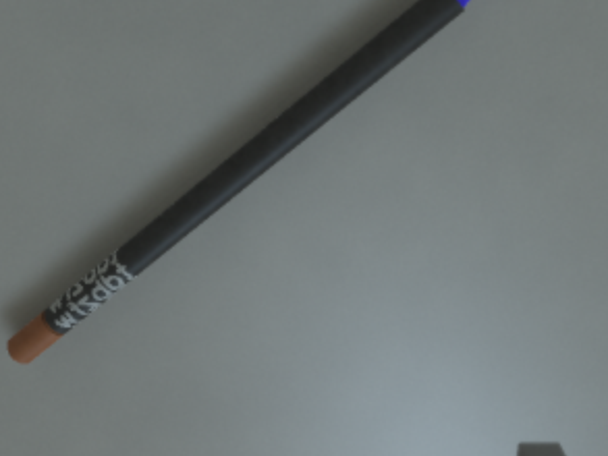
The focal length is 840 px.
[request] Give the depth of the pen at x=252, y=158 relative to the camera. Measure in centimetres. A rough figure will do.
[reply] About 18 centimetres.
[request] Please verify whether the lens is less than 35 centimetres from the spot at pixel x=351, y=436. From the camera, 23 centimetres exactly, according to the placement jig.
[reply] Yes.
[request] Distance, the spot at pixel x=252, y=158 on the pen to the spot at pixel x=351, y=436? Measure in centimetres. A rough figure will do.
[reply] About 9 centimetres.
